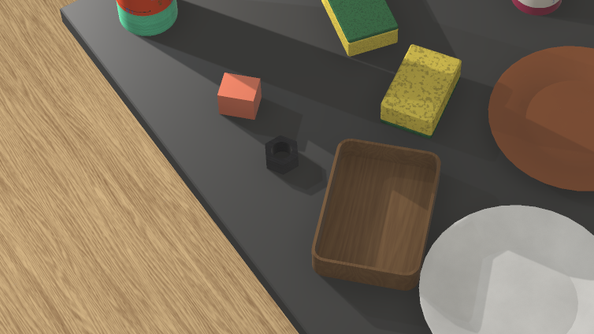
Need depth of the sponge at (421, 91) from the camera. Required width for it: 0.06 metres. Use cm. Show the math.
True size ≈ 7.3 cm
Edge pixels: (394, 78), (447, 103)
Apparent size = √((447 − 394)² + (103 − 78)²) = 59 px
Focal length ≈ 1610 px
Distance from the camera = focal length × true size ÷ apparent size = 1610 × 7.3 ÷ 59 = 199.2 cm
